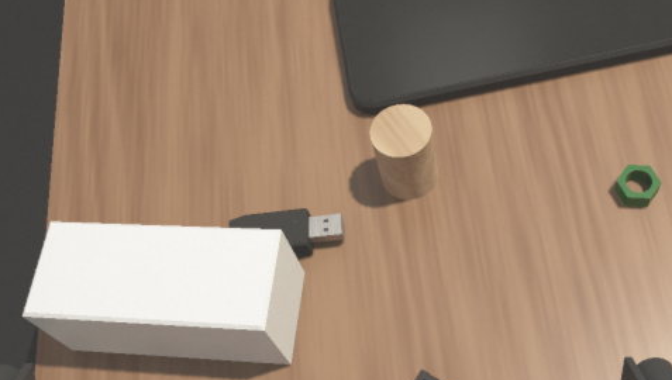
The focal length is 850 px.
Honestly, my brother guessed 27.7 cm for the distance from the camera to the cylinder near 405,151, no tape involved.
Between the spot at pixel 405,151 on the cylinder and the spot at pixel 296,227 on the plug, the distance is 4.8 cm.
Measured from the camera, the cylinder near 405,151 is 28.3 cm away.
